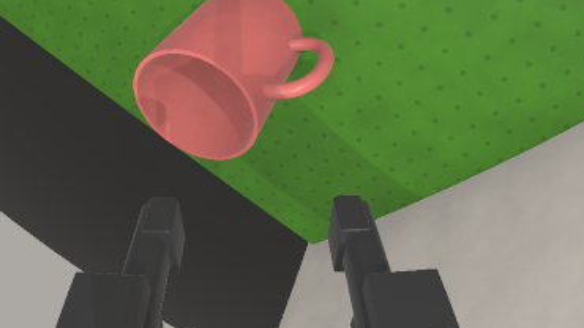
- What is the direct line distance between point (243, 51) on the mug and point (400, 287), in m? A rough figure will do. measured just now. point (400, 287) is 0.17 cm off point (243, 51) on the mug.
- 0.17 cm can't be right. It looks like about 0.17 m.
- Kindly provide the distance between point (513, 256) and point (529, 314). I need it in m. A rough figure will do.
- approximately 0.05 m
